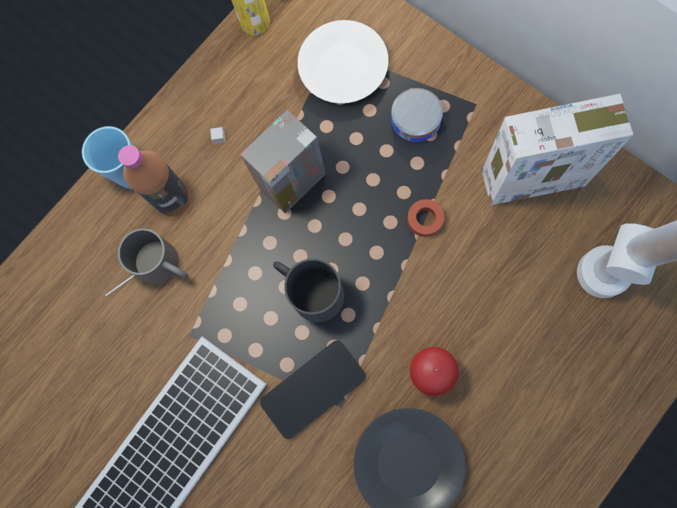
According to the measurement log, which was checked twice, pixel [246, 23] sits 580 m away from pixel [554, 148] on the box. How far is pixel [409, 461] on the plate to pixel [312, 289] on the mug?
306 mm
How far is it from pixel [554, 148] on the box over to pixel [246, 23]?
That 580 m doesn't fit this picture. I'd estimate 580 mm.
